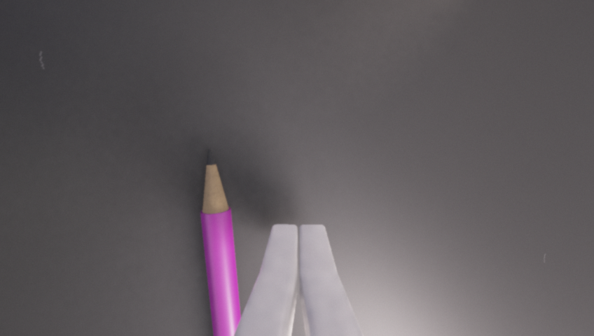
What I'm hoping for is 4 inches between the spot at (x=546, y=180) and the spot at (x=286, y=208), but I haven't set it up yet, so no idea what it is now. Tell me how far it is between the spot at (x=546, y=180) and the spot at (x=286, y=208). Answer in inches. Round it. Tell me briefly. The 3D distance between the spot at (x=546, y=180) and the spot at (x=286, y=208) comes to 6 inches.
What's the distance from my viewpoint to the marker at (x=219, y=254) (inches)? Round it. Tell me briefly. The distance from the camera to the marker at (x=219, y=254) is 4 inches.
